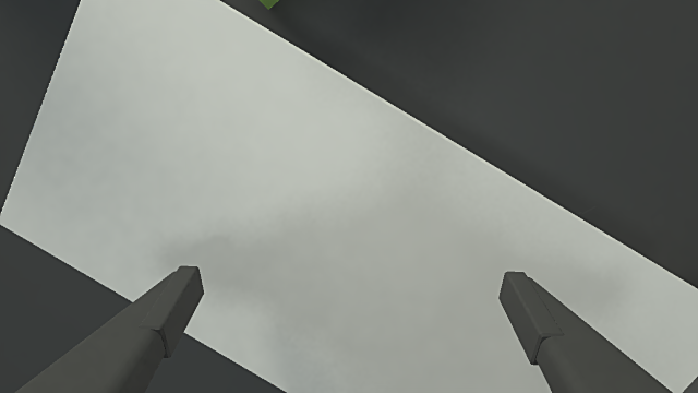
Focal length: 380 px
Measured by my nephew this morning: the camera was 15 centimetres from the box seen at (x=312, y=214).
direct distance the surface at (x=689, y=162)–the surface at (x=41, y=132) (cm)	30.1
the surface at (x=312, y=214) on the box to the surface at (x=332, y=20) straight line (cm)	10.9
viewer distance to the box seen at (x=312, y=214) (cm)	15
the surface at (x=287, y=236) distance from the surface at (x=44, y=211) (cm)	10.6
